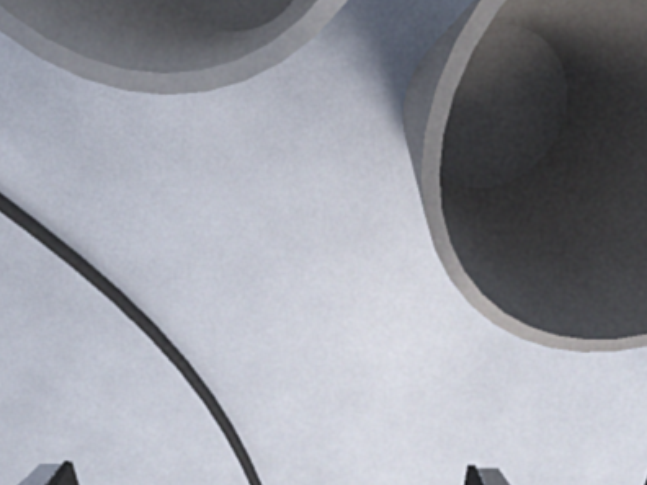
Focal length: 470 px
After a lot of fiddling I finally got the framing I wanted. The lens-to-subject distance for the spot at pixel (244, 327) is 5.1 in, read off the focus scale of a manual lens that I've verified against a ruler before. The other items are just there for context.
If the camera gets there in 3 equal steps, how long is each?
1.7 in
